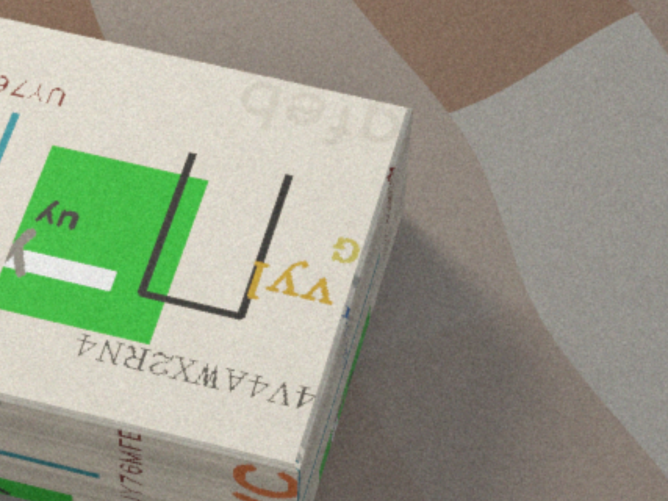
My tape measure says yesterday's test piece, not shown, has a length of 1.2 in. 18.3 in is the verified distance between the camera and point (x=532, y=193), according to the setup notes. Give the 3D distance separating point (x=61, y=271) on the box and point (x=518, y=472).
2.9 in.
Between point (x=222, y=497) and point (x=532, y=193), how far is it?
3.2 in.
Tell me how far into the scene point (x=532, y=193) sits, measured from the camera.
18.3 in.
